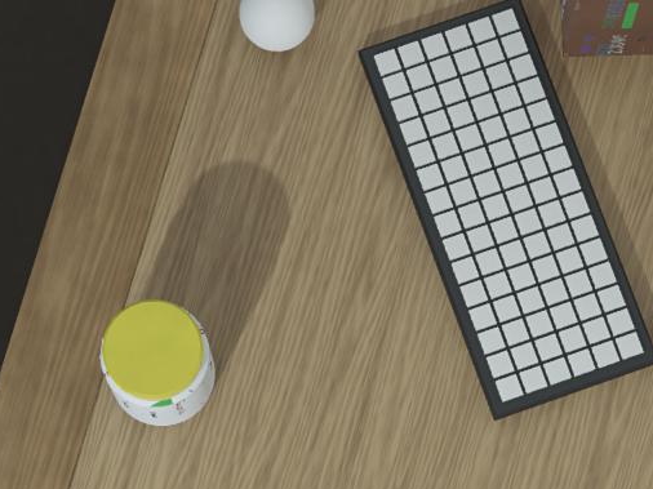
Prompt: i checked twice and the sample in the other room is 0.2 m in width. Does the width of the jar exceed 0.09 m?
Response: No.

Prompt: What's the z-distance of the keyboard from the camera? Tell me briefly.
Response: The depth at the keyboard is 1.92 m.

